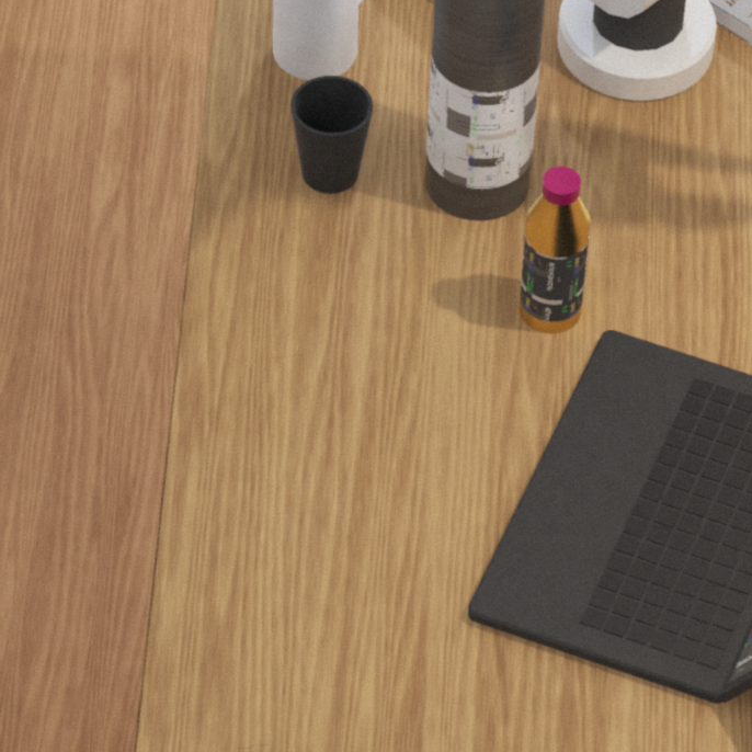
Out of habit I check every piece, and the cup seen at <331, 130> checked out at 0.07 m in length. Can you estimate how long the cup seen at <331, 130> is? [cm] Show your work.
Real size = 7.0 cm (given)
No estimate is needed, so the answer is 7.0 cm.
